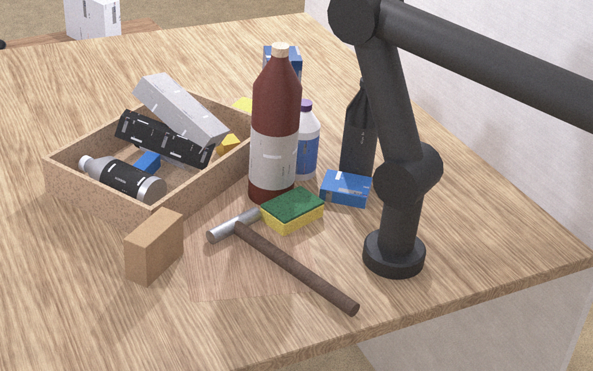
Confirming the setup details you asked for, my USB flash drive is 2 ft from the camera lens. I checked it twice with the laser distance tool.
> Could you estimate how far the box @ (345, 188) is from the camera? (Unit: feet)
About 4.9 ft
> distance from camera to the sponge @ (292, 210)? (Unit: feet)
About 4.6 ft
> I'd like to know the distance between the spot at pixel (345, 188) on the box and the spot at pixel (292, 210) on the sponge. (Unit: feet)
About 0.5 ft
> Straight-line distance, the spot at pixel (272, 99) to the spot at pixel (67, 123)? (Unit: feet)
About 1.8 ft
